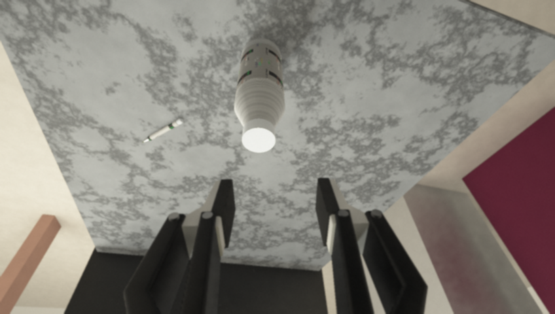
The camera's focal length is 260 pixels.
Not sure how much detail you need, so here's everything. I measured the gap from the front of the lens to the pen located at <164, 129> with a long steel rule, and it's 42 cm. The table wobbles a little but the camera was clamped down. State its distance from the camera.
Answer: The depth is 42 cm.
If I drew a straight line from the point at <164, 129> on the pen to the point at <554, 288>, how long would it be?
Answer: I get 176.4 cm.
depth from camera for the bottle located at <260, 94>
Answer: It's 24.6 cm away.
